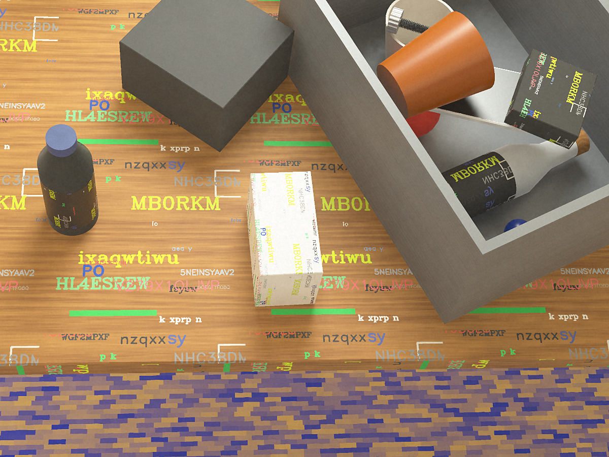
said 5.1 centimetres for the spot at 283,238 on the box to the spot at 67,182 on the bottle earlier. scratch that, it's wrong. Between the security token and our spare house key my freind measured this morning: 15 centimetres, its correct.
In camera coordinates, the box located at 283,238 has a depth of 116.1 centimetres.
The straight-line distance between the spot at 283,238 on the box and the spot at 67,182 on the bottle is 22.6 centimetres.
